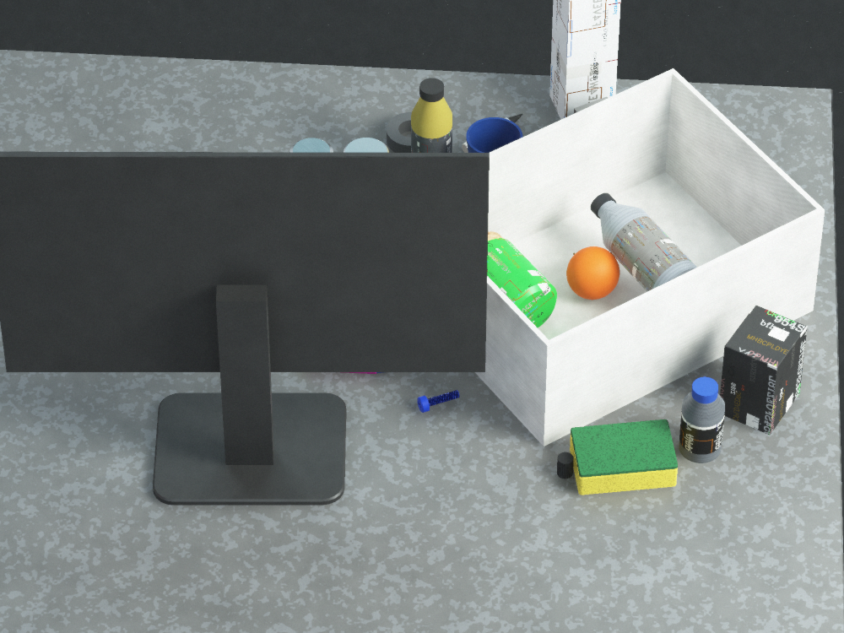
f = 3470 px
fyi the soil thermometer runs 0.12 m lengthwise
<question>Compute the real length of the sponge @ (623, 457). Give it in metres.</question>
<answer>0.12 m</answer>
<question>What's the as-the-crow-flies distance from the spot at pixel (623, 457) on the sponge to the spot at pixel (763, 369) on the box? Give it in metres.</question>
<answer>0.19 m</answer>
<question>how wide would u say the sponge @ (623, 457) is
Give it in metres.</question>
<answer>0.08 m</answer>
